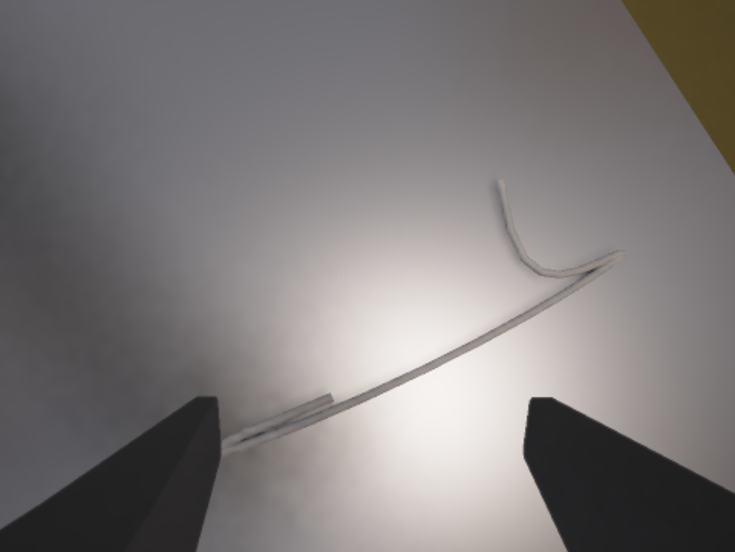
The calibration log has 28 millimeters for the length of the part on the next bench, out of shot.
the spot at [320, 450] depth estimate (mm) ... 171
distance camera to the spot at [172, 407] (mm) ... 162
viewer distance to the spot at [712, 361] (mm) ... 213
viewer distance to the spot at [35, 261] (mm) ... 158
